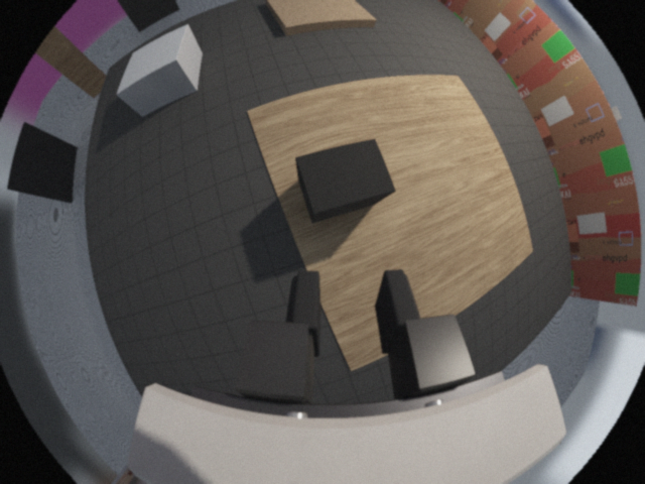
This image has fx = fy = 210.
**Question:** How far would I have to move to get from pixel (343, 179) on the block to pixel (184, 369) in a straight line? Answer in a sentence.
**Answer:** A string stretched from pixel (343, 179) on the block to pixel (184, 369) would measure 320 millimeters.

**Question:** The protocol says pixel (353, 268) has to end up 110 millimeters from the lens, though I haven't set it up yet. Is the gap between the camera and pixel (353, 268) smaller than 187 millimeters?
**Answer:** no

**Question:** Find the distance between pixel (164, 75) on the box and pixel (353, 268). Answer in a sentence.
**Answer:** The vector from pixel (164, 75) on the box to pixel (353, 268) has a length of 369 millimeters.

